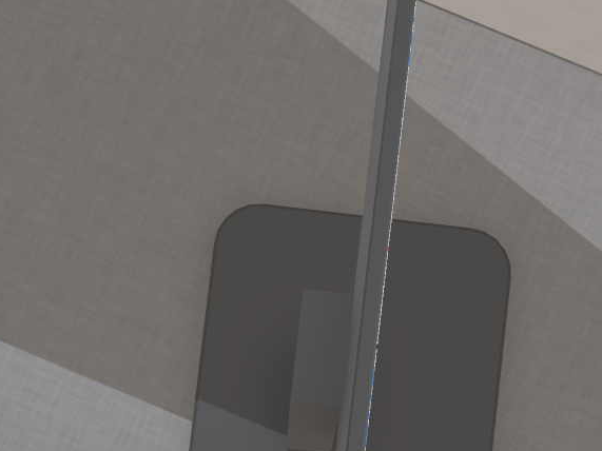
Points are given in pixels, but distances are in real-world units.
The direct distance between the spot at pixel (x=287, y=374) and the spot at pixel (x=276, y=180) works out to 0.11 m.
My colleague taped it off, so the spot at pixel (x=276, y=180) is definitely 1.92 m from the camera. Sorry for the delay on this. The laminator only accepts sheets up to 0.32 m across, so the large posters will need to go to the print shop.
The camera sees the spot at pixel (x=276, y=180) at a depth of 1.92 m.
